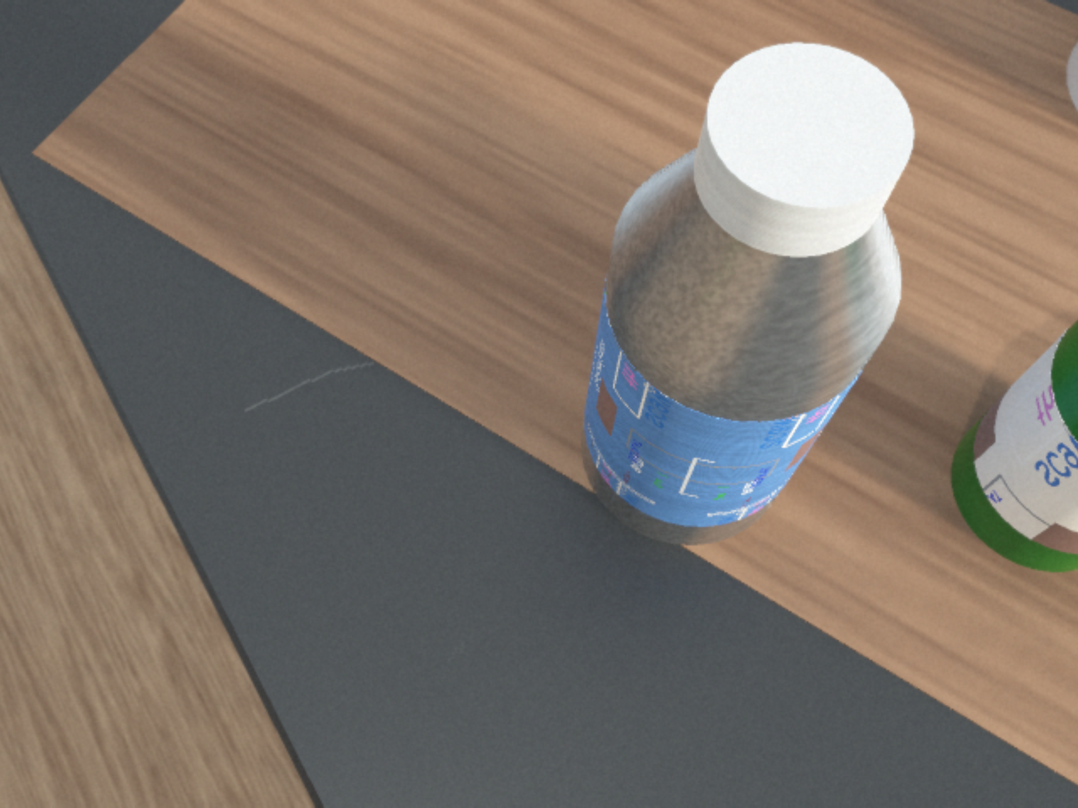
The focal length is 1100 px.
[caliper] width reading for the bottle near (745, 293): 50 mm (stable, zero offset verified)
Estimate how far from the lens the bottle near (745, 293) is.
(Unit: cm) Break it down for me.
Real size ≈ 5.0 cm (as stated)
Edge pixels: (623, 211), (861, 370)
Apparent size = √((861 − 623)² + (370 − 211)²) = 286 px
Depth = focal length × real size / apparent size = 1100 × 5.0 / 286 = 19.2 cm
